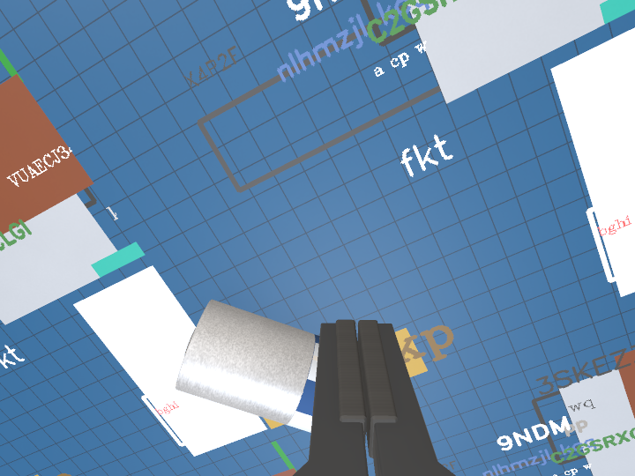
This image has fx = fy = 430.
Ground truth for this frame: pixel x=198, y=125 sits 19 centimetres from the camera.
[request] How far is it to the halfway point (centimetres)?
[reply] That comes to 9.5 centimetres.
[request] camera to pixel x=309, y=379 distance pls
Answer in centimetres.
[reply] The camera is 18.9 centimetres from pixel x=309, y=379.
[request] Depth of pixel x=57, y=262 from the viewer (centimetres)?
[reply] The camera is 21.8 centimetres from pixel x=57, y=262.
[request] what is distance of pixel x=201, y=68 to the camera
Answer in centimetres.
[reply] It's 18.1 centimetres away.
